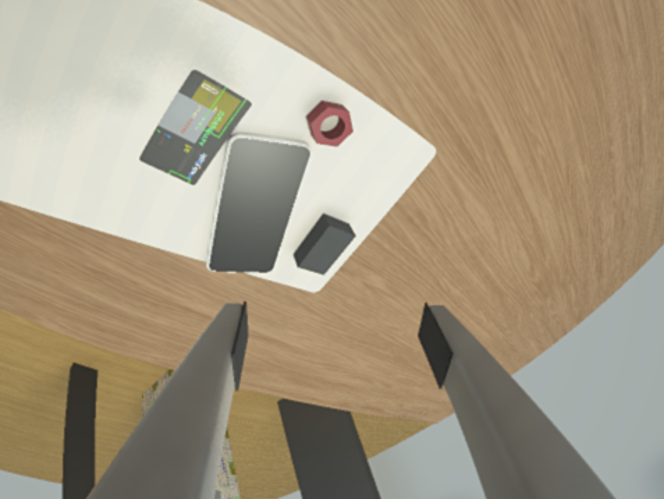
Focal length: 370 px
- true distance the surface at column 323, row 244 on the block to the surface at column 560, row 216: 39 cm
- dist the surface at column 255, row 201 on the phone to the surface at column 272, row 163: 4 cm
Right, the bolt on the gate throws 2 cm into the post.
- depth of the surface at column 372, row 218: 39 cm
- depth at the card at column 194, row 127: 26 cm
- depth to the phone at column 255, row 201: 32 cm
